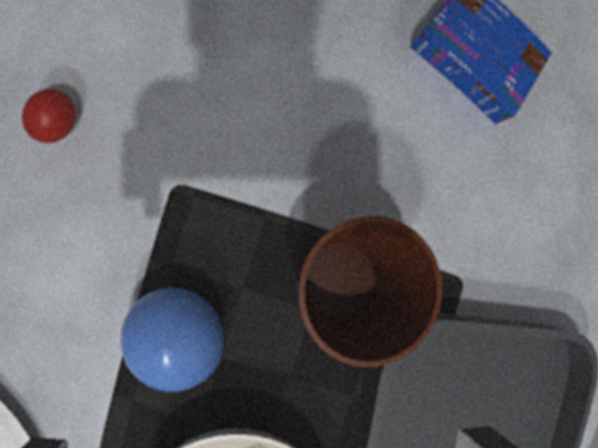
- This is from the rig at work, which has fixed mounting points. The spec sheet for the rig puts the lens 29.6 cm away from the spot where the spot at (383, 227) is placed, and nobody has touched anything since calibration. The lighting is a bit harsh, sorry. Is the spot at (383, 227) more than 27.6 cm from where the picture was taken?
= yes
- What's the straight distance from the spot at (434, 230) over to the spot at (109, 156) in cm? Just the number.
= 27.6
